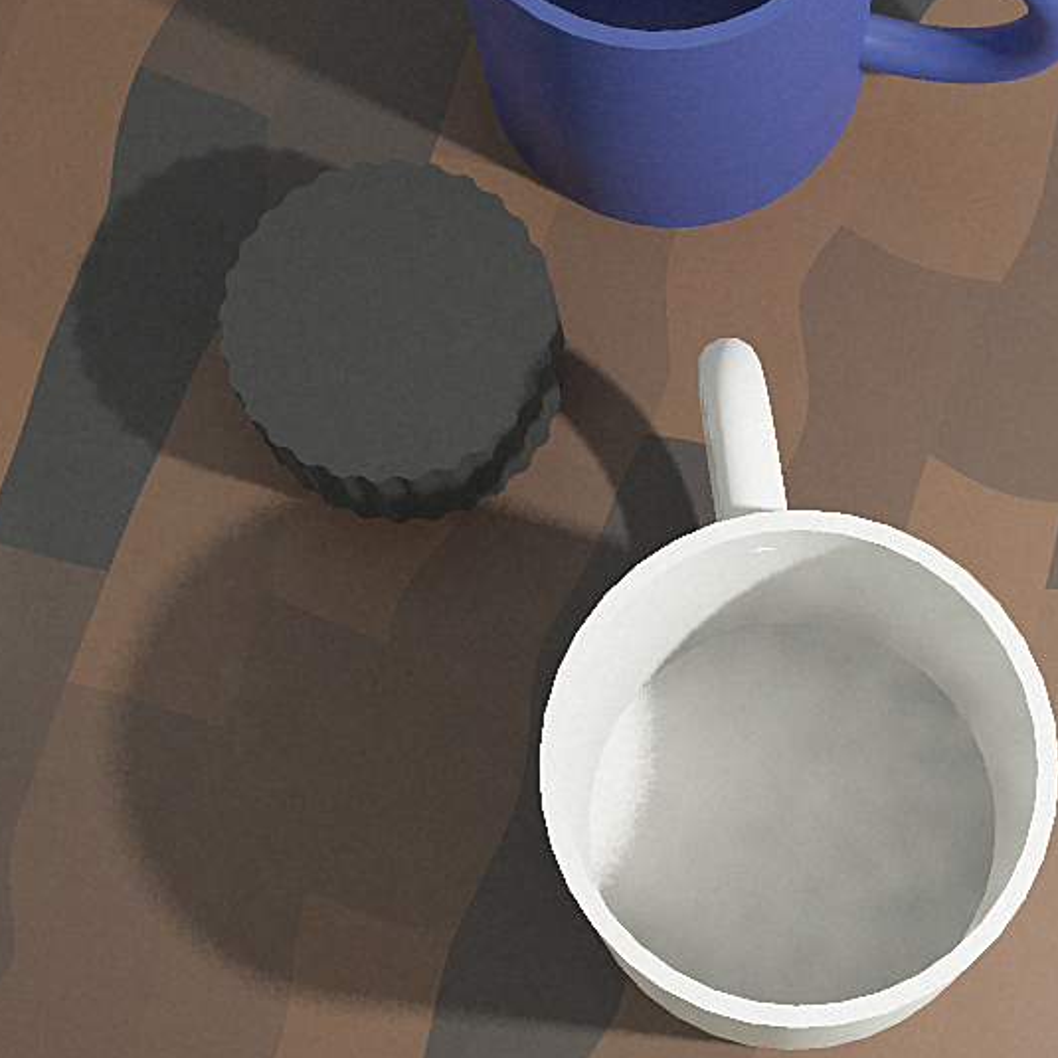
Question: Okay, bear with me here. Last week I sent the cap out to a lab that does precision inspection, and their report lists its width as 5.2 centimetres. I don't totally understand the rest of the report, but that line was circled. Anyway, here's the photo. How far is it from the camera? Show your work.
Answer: True size = 5.2 cm (given)
Edges: (231, 388), (554, 296)
Apparent size = √((554 - 231)² + (388 - 296)²) = 336 px
Focal length ≈ 2880 px
Depth = focal length × true size / apparent size = 2880 × 5.2 / 336 = 44.6 cm
